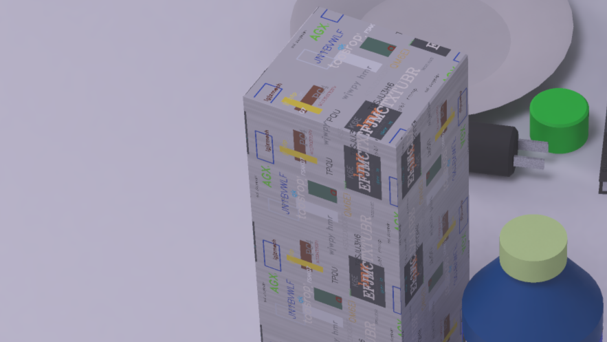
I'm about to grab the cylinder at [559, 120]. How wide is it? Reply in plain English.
The span of the cylinder at [559, 120] from edge to edge is 0.03 m.
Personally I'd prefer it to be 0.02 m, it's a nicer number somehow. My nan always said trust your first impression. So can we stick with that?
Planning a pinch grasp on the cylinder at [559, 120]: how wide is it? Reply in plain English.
Measured across, the cylinder at [559, 120] comes to 0.03 m.
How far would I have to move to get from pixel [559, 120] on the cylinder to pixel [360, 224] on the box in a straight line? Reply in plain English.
The distance from pixel [559, 120] on the cylinder to pixel [360, 224] on the box is 0.25 m.
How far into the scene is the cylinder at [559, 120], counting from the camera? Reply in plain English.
The cylinder at [559, 120] sits 1.6 m from the camera.
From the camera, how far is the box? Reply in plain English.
The depth of the box is 1.37 m.
